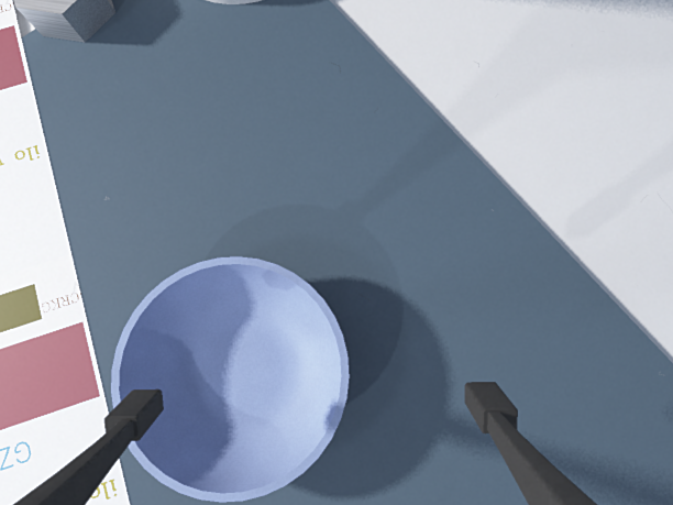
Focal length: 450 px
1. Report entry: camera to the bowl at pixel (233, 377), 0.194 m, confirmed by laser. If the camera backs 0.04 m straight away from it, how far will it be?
0.234 m
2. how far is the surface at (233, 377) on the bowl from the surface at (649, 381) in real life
0.182 m
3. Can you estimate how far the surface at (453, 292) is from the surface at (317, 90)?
0.119 m
